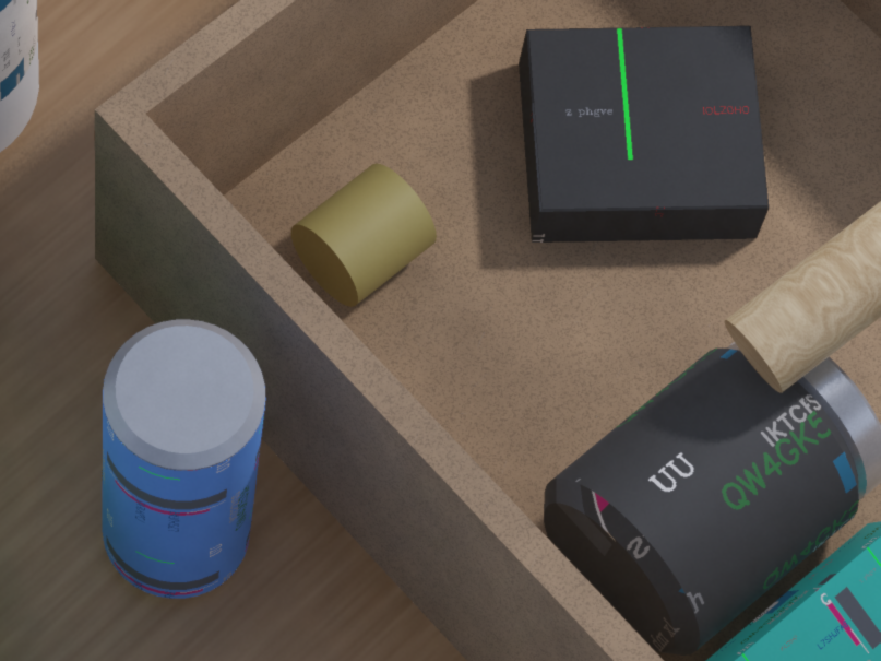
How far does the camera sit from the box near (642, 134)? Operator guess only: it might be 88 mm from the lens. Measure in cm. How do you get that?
Real size: about 8.7 cm
Edge pixels: (524, 136), (761, 132)
Size in pixels = sqrt((761 - 524)^2 + (136 - 132)^2) = 237 px
Focal length: about 3500 px
Distance from the camera = focal length * real size / size in pixels = 3500 * 8.7 / 237 = 128.5 cm
